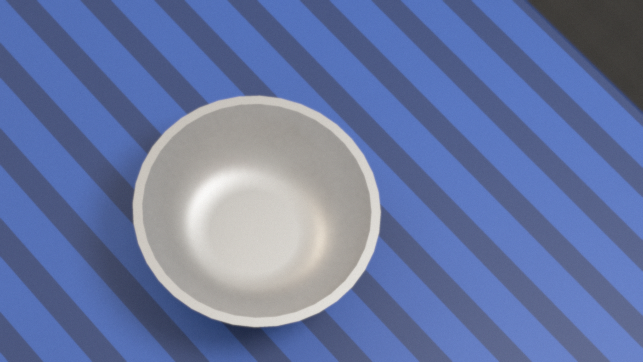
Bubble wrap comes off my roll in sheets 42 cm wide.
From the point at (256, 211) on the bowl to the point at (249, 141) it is 2.4 cm.
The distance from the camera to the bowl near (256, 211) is 51.1 cm.
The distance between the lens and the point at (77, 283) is 50 cm.
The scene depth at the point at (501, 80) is 54.4 cm.
